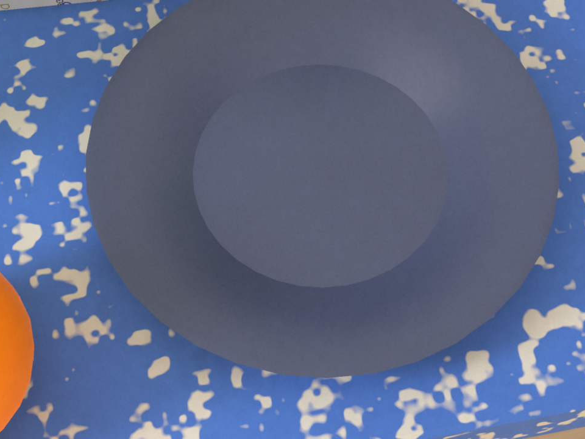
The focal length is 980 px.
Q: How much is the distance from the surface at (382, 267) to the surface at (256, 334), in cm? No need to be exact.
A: 5 cm
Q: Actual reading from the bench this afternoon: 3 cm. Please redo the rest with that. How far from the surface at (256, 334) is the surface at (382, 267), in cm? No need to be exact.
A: 3 cm
